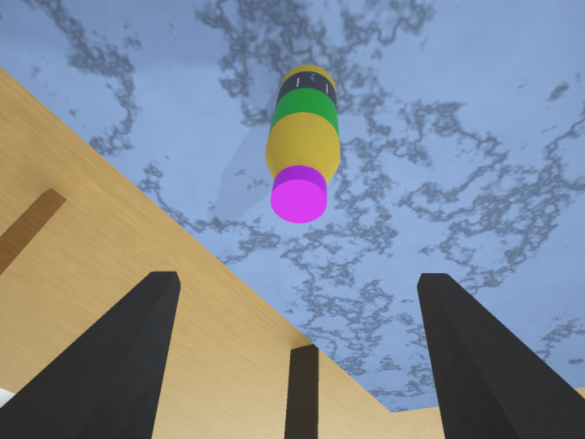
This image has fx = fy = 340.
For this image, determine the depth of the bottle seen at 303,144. 7.4 inches.
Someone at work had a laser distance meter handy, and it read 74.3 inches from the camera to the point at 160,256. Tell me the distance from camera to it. 74.3 inches.
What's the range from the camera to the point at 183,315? 90.4 inches.
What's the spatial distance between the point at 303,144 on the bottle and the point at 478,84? 7 inches.
